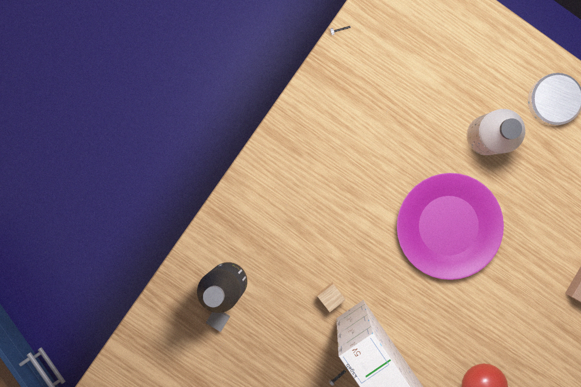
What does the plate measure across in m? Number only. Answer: 0.18
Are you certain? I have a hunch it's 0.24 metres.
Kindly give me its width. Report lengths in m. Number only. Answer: 0.18
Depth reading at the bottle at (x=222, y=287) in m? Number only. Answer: 1.26
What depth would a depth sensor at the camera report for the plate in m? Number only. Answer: 1.42
